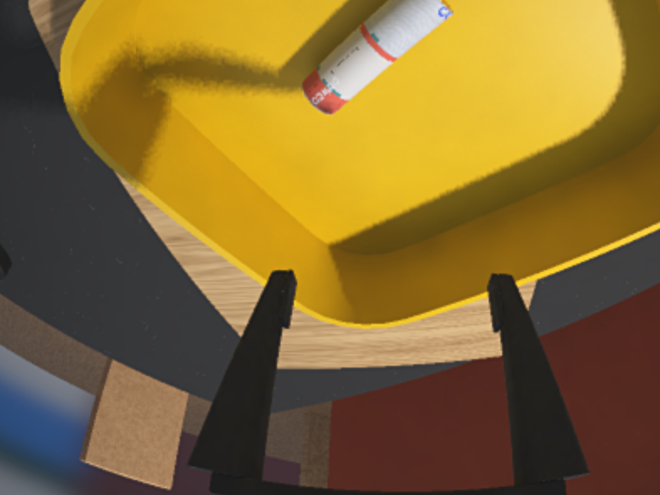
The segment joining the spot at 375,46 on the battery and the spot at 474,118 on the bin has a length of 71 mm.
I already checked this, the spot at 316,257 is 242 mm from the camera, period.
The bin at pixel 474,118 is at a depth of 172 mm.
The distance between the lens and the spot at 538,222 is 193 mm.
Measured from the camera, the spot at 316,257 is 242 mm away.
